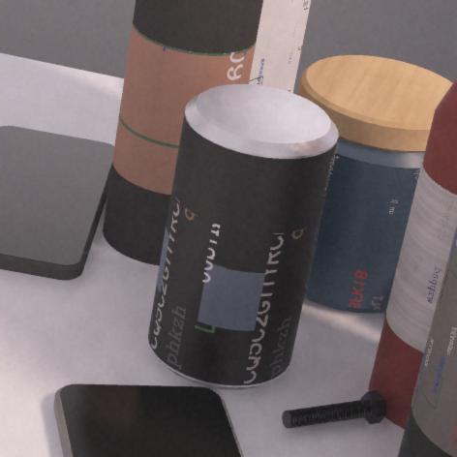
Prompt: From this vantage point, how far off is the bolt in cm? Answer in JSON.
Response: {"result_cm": 73.3}

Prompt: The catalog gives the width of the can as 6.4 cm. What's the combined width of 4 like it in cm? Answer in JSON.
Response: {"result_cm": 25.6}

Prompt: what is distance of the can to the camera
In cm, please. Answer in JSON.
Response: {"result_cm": 70.6}

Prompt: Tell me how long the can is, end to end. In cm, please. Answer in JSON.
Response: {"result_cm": 13.2}

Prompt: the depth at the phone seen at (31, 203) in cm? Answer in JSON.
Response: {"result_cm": 85.8}

